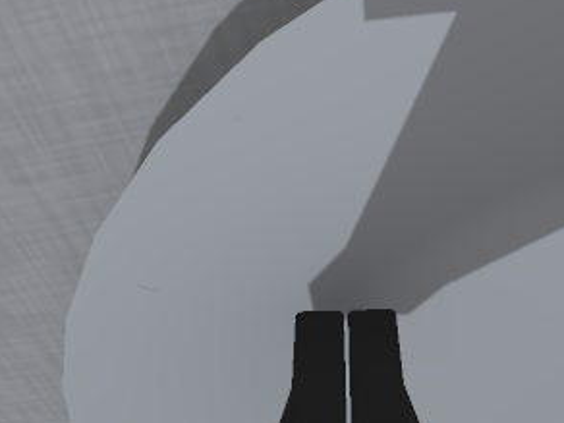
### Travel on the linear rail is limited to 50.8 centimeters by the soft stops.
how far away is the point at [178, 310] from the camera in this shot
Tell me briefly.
About 12.4 centimeters.

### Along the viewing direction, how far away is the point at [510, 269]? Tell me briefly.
The camera is 12.5 centimeters from the point at [510, 269].

